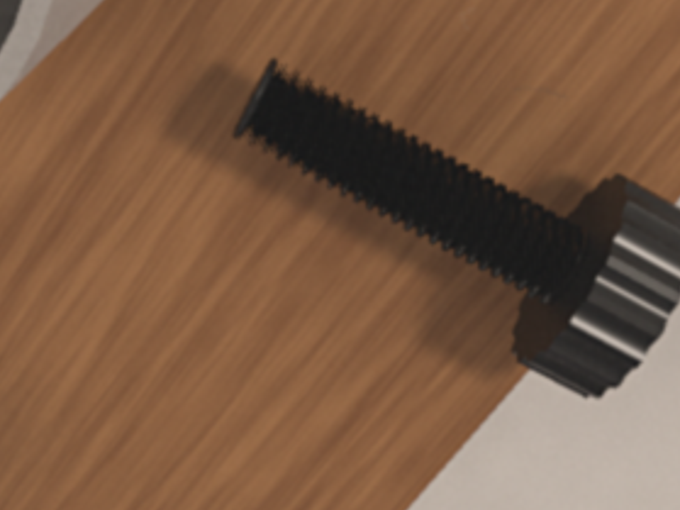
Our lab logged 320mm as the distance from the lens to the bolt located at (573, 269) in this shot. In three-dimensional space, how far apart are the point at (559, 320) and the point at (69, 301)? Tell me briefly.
127mm
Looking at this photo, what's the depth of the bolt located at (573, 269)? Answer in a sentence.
It's 320mm away.
